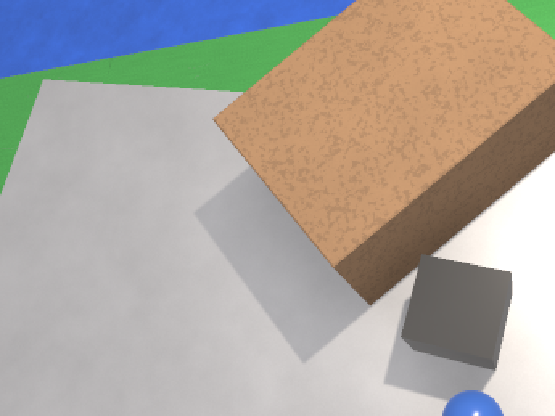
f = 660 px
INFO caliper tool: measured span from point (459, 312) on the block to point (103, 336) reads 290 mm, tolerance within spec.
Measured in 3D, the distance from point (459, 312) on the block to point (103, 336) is 290 mm.
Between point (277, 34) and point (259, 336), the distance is 266 mm.
